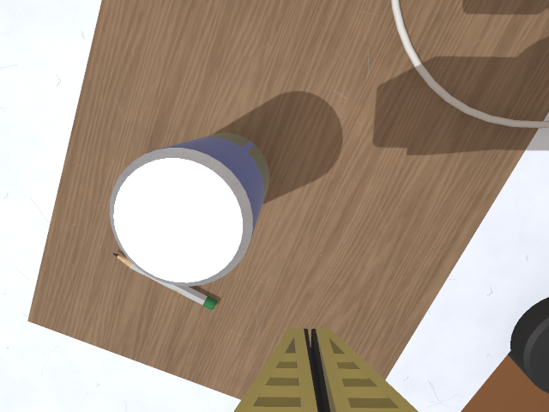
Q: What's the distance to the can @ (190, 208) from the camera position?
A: 14.8 centimetres.
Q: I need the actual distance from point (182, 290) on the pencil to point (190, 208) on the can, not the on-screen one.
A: 16.1 centimetres.
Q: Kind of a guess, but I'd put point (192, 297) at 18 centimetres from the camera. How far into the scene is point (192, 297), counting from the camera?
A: 28.9 centimetres.
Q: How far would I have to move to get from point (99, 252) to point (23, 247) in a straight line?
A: 6.7 centimetres.
